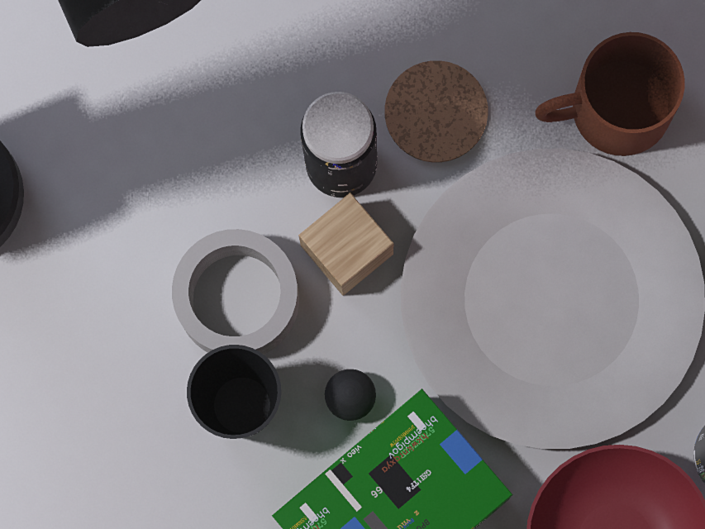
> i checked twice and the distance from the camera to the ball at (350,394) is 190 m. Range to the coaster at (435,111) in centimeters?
201 cm.
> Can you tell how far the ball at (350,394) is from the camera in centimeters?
I think there's been a mix-up: it looks like 194 cm, not 190 m.
